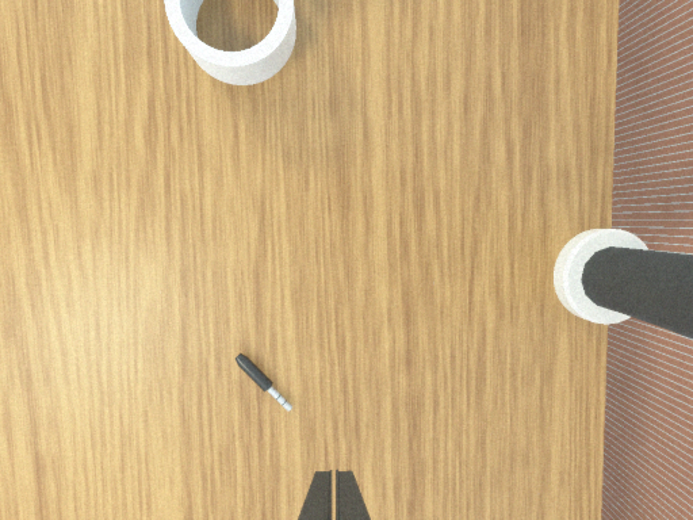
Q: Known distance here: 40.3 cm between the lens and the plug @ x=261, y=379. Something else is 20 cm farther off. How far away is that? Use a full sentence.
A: That would be 60.3 cm.
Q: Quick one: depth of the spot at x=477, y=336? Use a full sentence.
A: The camera depth at the spot at x=477, y=336 is 42.5 cm.
